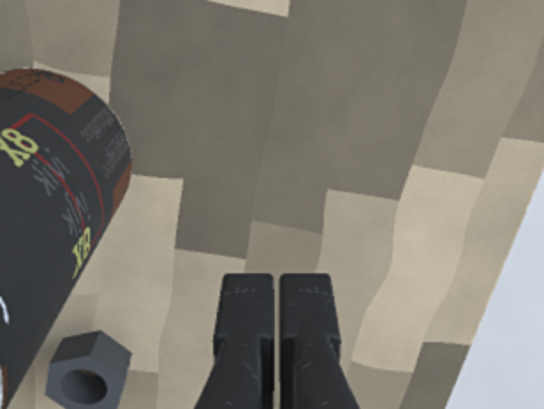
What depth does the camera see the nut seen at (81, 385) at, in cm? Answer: 25 cm
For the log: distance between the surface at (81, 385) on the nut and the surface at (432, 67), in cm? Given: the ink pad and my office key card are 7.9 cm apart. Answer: 20 cm
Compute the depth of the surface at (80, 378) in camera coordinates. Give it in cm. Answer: 25 cm
